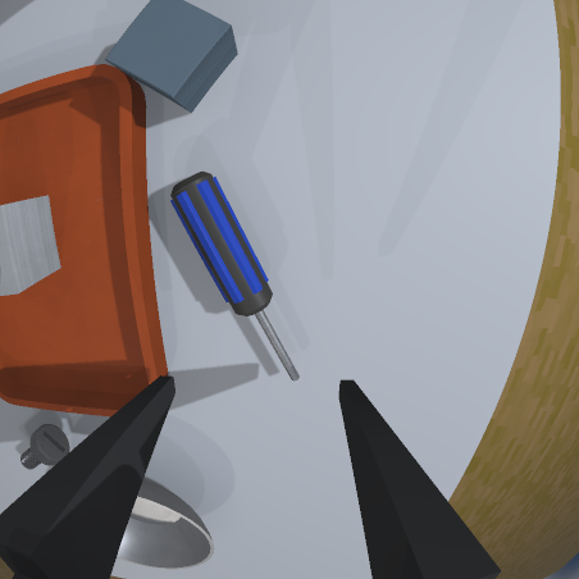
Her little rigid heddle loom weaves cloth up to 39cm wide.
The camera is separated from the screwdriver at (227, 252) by 15cm.
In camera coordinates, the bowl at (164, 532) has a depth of 24cm.
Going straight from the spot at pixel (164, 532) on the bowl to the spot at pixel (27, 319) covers 22cm.
